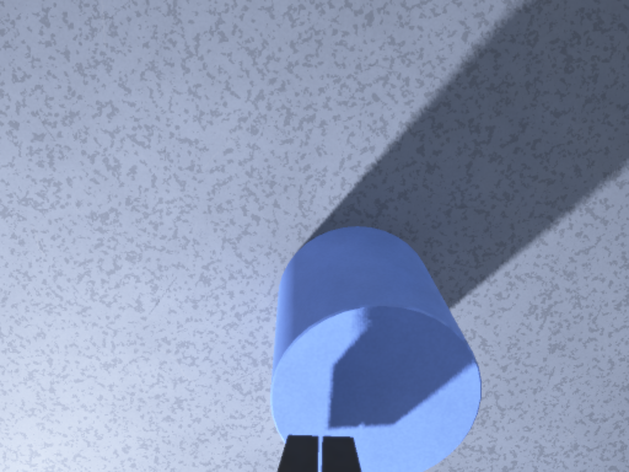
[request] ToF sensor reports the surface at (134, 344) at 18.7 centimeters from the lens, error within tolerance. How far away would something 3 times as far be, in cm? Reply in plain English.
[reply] It works out to 56.1 centimeters.
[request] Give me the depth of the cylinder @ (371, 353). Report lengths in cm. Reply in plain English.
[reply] The z-distance from the camera to the cylinder @ (371, 353) is 12.8 centimeters.
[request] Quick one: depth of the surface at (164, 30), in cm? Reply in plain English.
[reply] The depth at the surface at (164, 30) is 15.5 centimeters.
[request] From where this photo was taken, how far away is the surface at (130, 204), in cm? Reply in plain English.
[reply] Measured from the camera, the surface at (130, 204) is 17.1 centimeters away.
